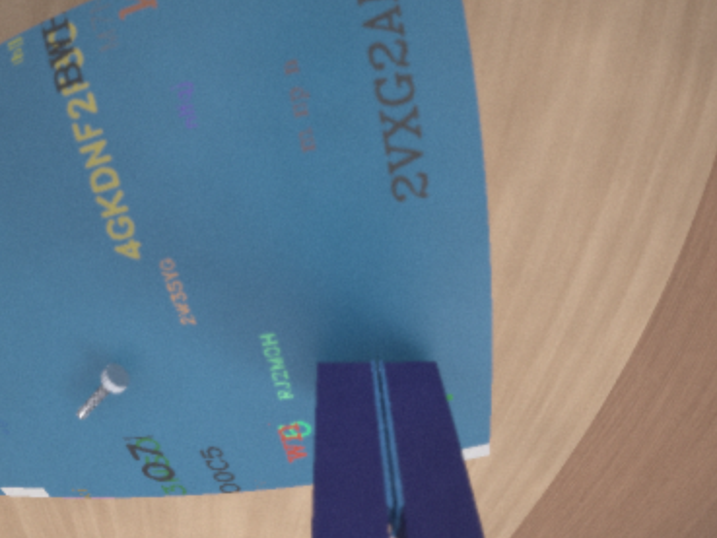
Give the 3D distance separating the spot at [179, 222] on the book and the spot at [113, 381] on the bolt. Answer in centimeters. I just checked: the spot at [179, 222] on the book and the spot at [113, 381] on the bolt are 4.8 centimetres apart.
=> That's given as 4.8 centimetres.
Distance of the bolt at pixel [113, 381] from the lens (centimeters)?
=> 11.1 centimetres from the camera.
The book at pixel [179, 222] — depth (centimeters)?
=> 10.2 centimetres.
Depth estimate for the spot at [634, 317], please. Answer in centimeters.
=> It's 14.8 centimetres away.
